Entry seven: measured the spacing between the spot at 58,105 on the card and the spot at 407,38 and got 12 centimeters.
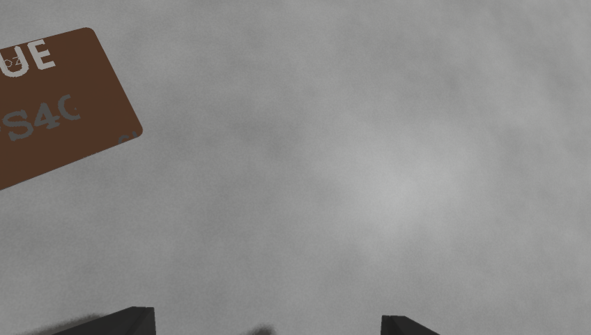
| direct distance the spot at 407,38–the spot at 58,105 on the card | 12 centimeters |
